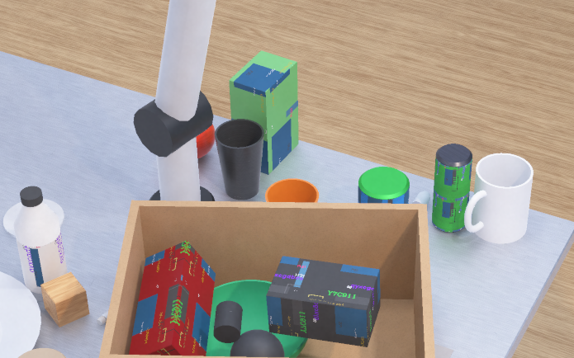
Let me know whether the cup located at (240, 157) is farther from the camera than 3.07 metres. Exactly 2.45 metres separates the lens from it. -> No
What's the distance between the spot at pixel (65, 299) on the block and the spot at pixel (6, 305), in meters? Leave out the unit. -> 0.12
